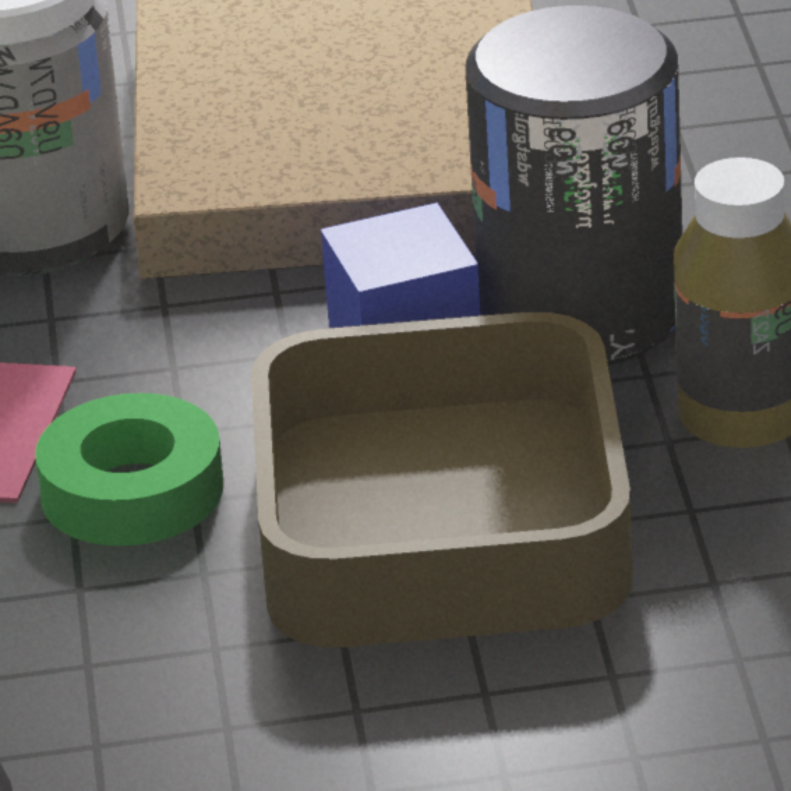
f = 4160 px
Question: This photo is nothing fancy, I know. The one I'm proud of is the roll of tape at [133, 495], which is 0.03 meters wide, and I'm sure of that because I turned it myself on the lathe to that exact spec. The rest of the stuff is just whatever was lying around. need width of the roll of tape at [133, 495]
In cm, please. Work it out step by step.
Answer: Real size = 3.0 cm (your figure)
No estimate is needed, so the answer is 3.0 cm.
